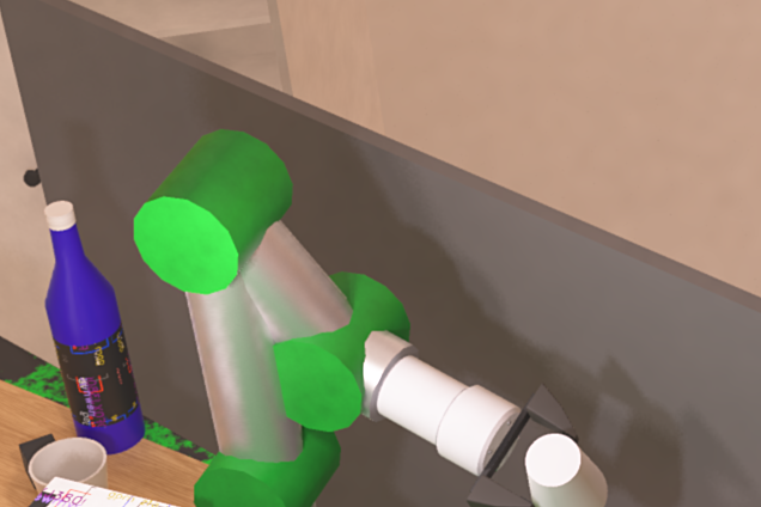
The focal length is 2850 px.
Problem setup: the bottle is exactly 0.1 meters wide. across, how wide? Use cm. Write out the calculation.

Actual size ≈ 10.0 cm (your figure)
No estimate is needed, so the answer is 10.0 cm.
